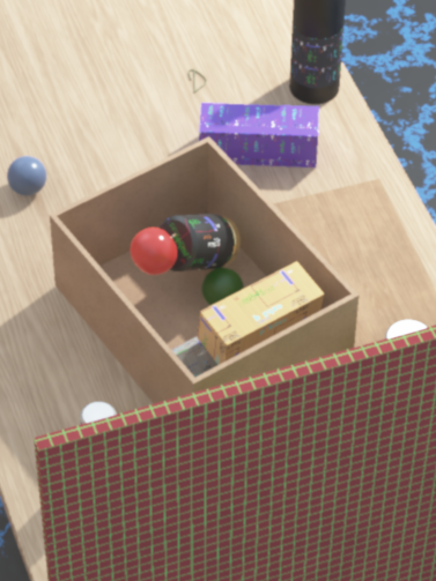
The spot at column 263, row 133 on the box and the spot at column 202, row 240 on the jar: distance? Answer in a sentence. It's about 0.32 m.
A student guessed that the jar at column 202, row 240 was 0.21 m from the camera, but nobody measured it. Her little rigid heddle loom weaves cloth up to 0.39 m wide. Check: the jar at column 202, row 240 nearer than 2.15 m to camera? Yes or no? No.
